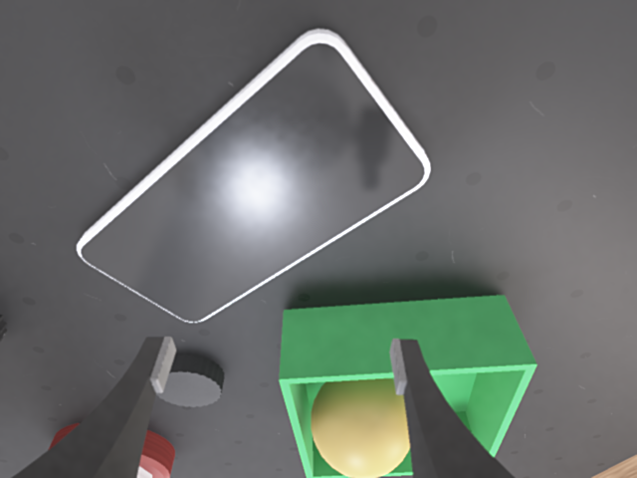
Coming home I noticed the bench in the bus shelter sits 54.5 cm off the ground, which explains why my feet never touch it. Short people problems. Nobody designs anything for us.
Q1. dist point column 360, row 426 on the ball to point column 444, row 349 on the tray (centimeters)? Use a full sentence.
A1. Measured in 3D, the distance from point column 360, row 426 on the ball to point column 444, row 349 on the tray is 5.7 cm.

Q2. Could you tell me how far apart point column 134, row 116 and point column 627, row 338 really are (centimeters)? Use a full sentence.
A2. Point column 134, row 116 and point column 627, row 338 are 27.7 cm apart.

